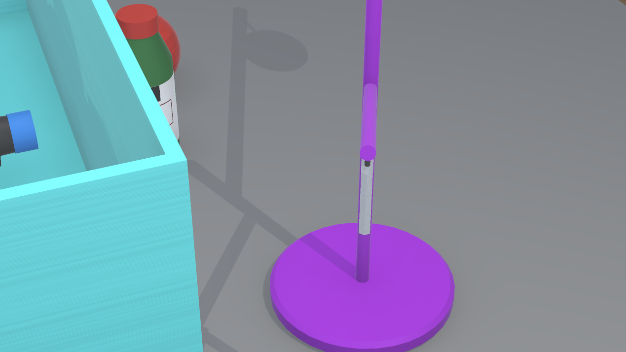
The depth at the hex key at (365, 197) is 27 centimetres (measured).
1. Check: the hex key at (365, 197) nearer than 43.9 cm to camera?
Yes
